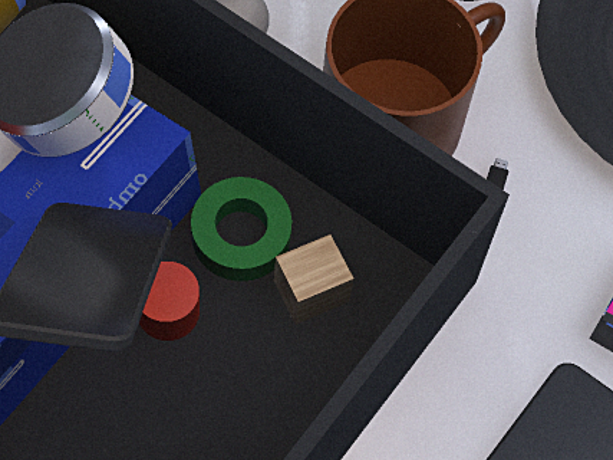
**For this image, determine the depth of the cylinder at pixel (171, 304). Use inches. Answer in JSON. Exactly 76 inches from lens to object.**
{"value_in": 76}

